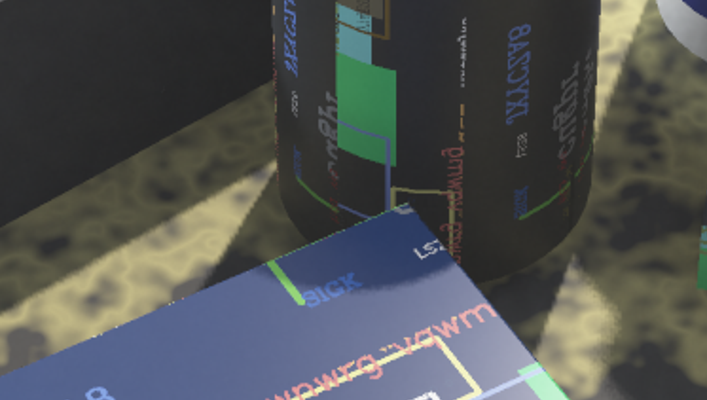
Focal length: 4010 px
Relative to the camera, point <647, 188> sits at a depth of 1.027 m.
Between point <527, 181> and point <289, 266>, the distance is 0.084 m.
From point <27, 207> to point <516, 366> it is 0.175 m.
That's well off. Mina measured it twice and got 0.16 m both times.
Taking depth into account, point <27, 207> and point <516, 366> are 0.16 m apart.
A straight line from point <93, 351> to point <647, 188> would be 0.171 m long.
